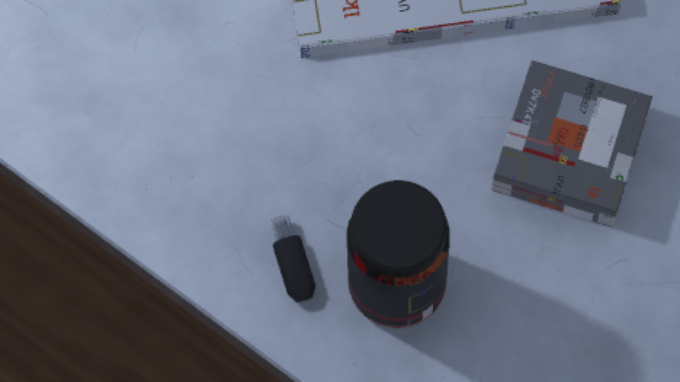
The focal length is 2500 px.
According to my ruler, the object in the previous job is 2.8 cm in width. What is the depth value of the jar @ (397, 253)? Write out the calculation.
Real span ≈ 5.8 cm
Edge pixels: (347, 254), (448, 254)
Span in pixels = 448 - 347 = 101 px
Depth = focal length * real span / span in pixels = 2500 * 5.8 / 101 = 143.6 cm
